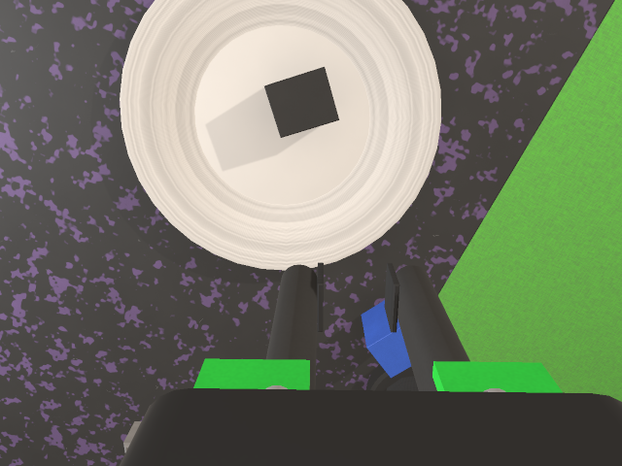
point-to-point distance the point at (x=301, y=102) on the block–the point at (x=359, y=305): 19.7cm
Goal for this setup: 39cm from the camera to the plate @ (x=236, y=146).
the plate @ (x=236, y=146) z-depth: 39.3cm
